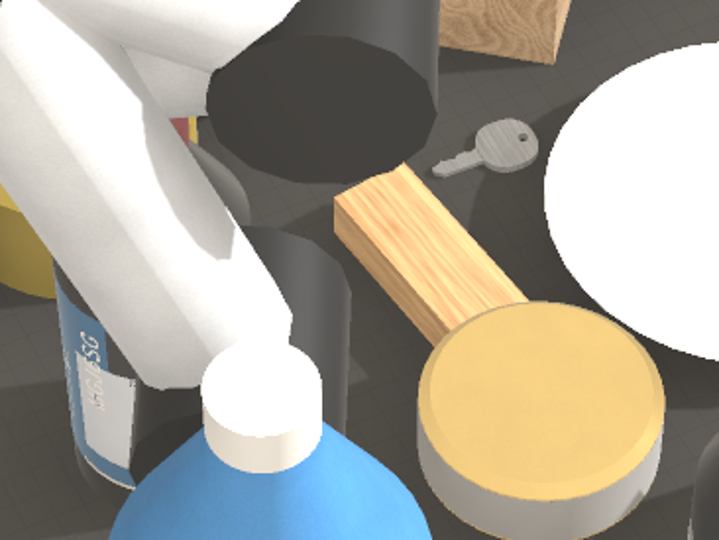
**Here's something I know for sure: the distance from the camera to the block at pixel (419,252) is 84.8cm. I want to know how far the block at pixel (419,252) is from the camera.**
84.8cm.

